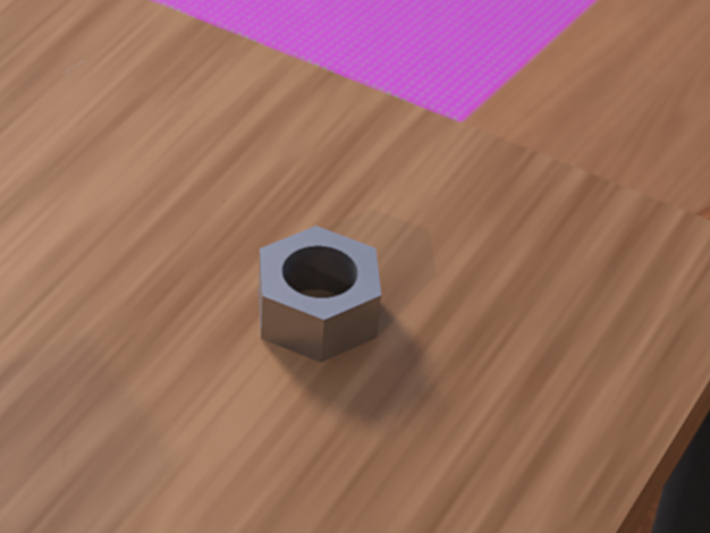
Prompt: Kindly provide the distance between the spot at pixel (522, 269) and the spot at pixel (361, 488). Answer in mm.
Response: Approximately 58 millimeters.

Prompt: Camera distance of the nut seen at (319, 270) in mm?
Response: 339 millimeters from the camera.

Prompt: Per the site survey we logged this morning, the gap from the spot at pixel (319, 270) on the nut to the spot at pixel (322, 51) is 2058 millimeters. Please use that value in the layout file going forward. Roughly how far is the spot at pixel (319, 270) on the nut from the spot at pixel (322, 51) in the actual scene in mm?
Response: I get 2058 millimeters.

